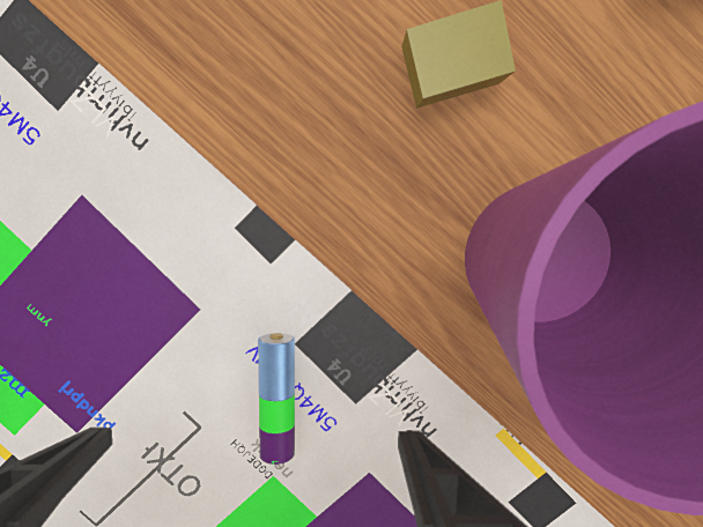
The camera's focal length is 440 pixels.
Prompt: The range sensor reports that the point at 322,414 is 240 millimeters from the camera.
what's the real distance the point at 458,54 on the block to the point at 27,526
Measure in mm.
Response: Approx. 220 millimeters

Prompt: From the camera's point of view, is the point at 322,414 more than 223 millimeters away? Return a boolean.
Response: True

